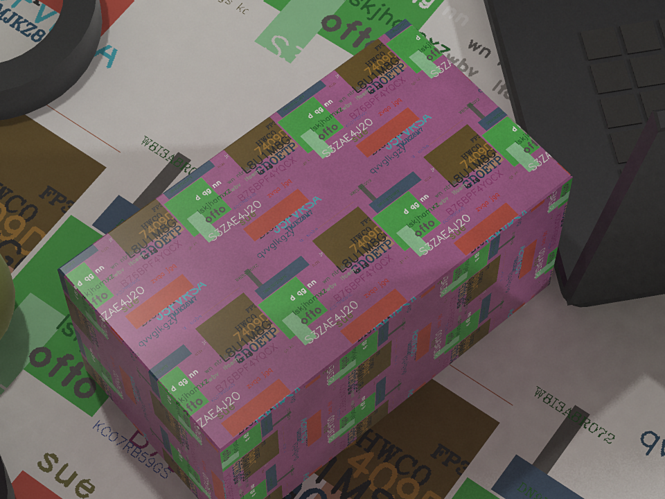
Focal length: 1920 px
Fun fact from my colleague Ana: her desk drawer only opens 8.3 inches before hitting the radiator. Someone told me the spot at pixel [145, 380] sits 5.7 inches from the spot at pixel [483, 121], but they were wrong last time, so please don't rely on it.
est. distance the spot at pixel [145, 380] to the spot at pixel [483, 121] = 6.8 inches
